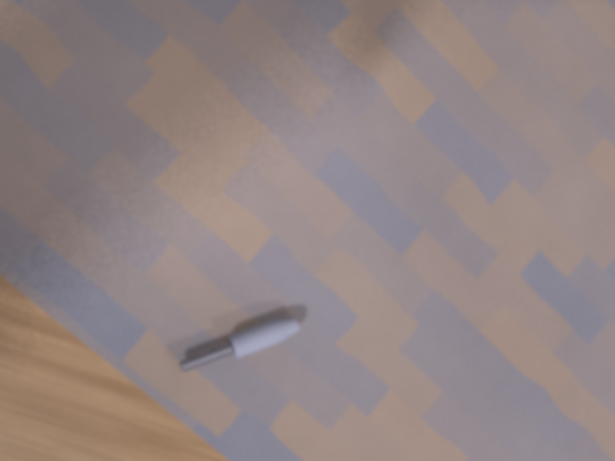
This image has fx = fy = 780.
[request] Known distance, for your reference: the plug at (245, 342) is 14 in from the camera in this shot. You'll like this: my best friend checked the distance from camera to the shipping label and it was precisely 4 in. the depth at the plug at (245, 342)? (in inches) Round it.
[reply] 14 in.
